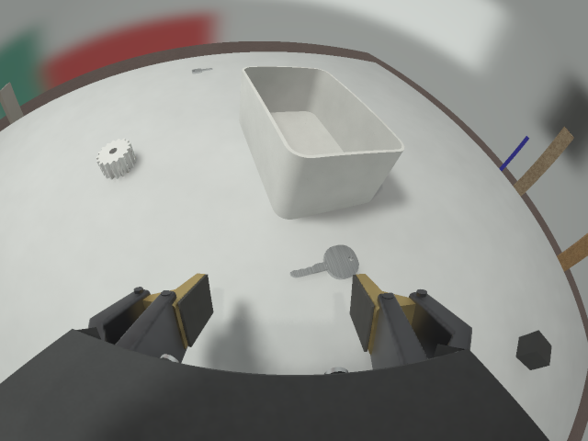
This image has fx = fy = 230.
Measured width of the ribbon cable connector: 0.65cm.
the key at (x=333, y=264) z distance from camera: 17.2cm
